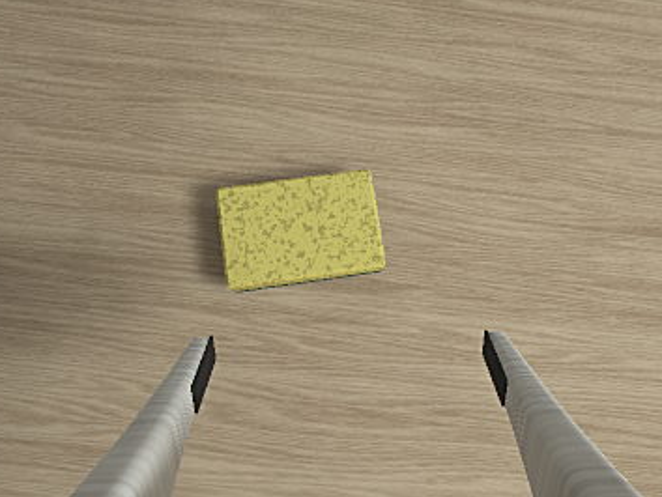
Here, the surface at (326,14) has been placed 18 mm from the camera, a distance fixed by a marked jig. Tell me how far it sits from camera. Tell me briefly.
18 mm can't be right. It looks like about 376 mm.
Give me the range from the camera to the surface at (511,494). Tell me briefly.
I'd estimate 316 mm.
